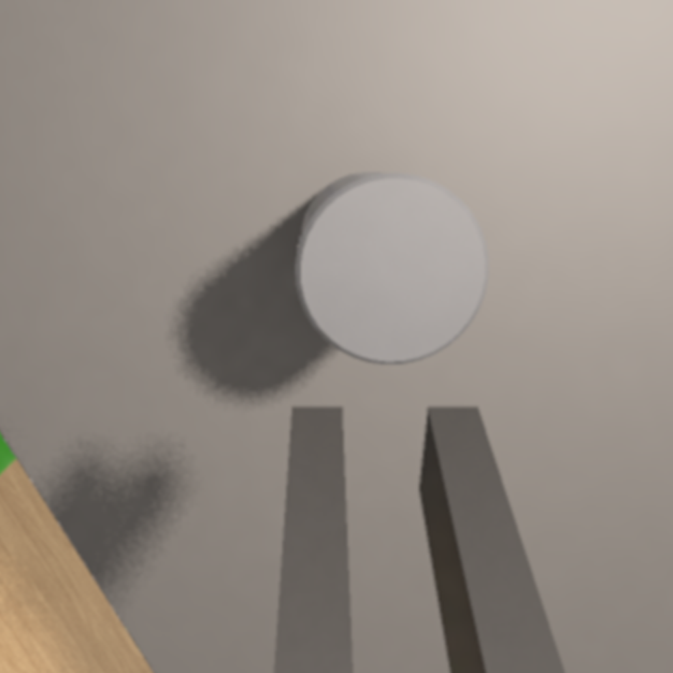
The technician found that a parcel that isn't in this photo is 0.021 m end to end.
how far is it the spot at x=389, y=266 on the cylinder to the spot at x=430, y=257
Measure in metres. 0.011
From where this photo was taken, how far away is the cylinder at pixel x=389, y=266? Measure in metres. 0.149
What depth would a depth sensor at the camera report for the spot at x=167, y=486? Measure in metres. 0.249
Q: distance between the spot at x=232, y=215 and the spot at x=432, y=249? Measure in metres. 0.098
